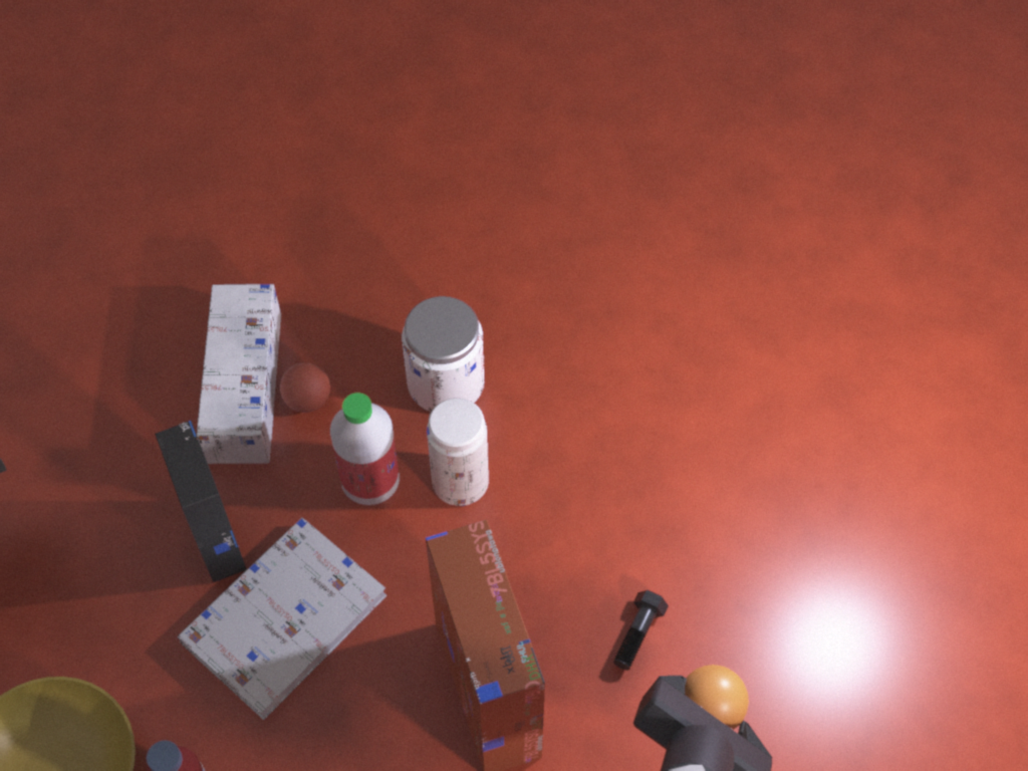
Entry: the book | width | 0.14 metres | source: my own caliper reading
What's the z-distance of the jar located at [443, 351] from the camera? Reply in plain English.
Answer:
The depth is 1.87 metres.
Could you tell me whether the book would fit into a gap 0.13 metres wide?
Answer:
No.
